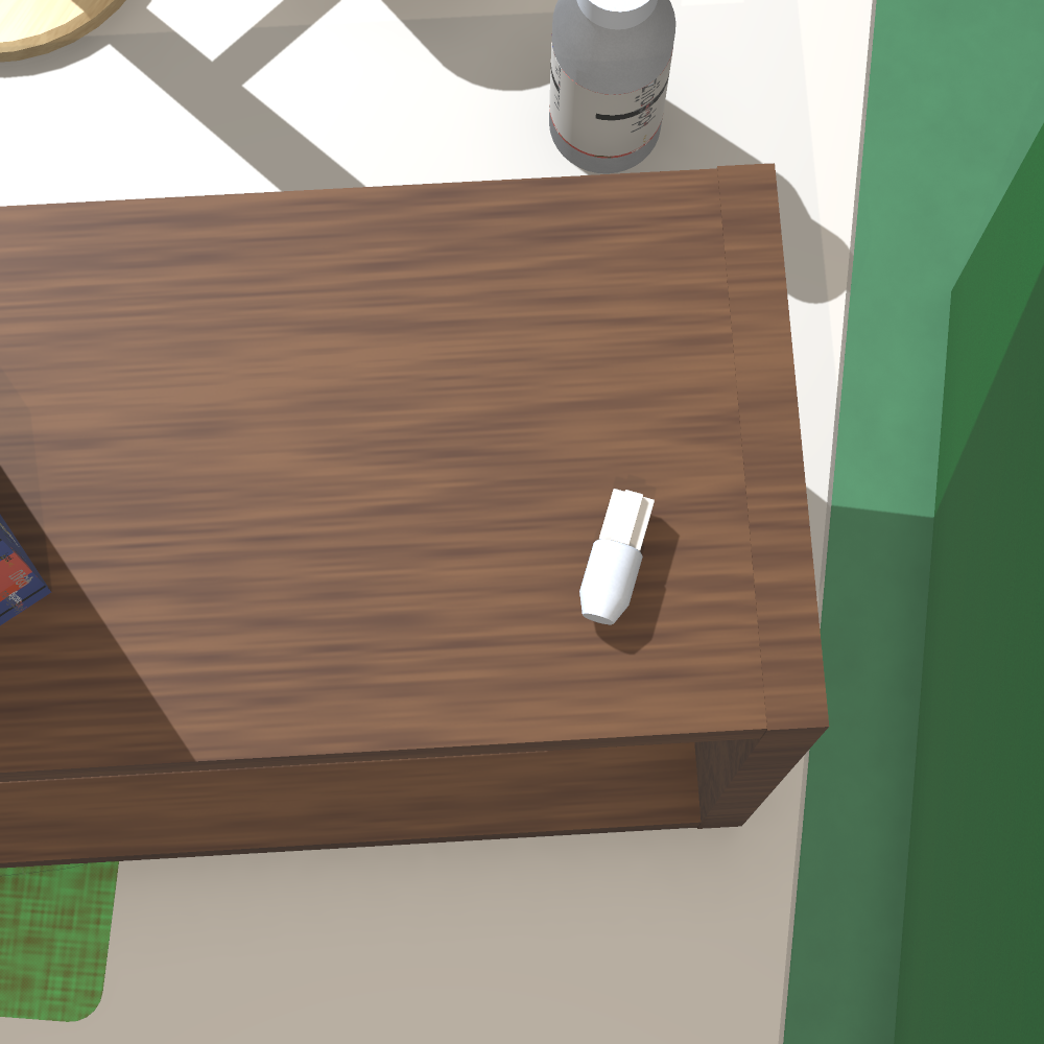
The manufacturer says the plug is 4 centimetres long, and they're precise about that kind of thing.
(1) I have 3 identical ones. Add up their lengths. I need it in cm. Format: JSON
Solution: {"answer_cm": 12}
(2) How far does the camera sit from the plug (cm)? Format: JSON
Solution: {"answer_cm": 60.7}
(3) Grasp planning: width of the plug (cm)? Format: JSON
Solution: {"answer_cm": 1.5}
